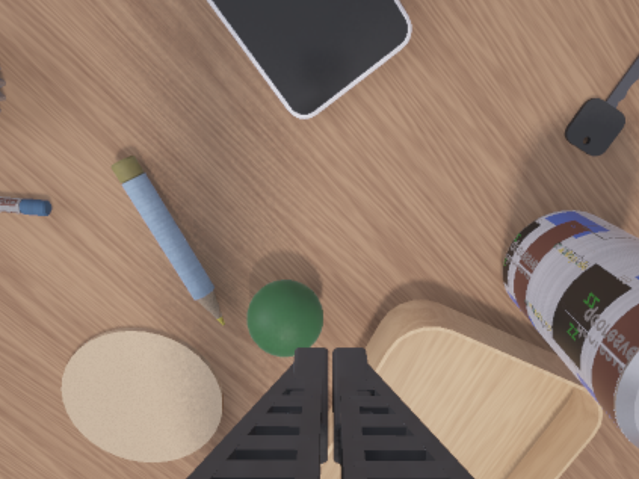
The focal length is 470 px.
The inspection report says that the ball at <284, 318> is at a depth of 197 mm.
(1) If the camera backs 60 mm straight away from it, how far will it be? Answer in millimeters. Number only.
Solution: 257
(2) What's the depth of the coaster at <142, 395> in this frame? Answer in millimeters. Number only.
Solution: 246
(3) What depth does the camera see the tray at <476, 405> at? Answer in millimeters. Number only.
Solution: 247
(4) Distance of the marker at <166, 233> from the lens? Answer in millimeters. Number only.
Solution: 209
